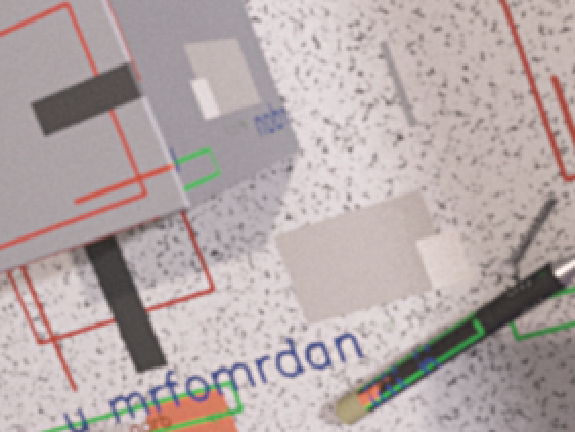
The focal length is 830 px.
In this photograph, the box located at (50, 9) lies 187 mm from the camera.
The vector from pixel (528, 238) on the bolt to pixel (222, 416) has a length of 122 mm.
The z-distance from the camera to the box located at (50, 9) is 187 mm.
